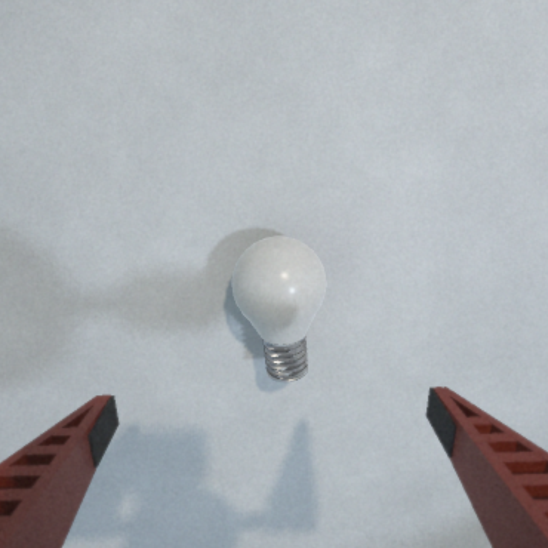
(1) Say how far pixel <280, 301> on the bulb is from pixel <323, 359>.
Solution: 9 cm.
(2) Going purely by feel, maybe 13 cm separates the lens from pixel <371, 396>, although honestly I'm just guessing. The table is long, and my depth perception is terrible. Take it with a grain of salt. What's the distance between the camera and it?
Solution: 29.8 cm.
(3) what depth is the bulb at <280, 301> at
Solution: 21.2 cm.
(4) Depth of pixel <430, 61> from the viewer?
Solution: 22.5 cm.
